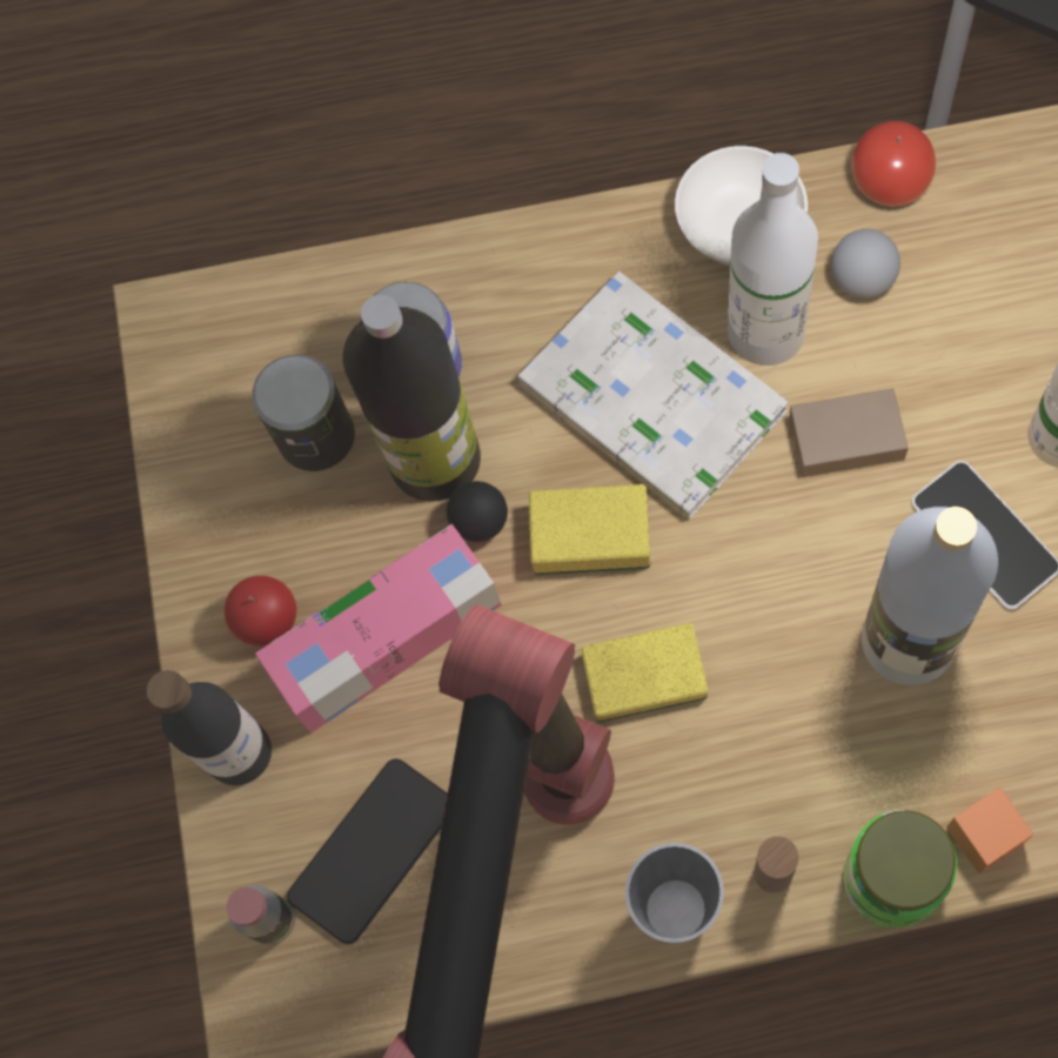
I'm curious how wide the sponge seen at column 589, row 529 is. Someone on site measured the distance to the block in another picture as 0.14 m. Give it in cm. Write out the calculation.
Distance from the camera ≈ 162.5 cm
Edge pixels: (530, 533), (647, 526)
Apparent size = √((647 - 530)² + (533 - 526)²) = 117 px
Focal length ≈ 1780 px
True size = distance from the camera × apparent size / focal length = 162.5 × 117 / 1780 = 10.7 cm
